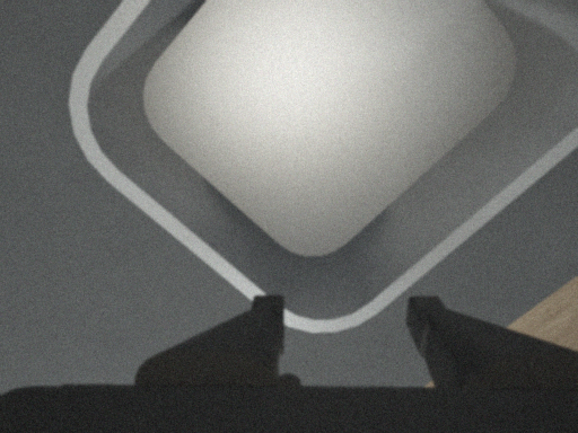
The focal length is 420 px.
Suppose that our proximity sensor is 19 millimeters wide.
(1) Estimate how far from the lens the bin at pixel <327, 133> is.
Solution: approximately 176 millimeters
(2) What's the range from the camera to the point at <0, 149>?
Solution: approximately 179 millimeters
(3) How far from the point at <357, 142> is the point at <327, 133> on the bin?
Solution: approximately 13 millimeters
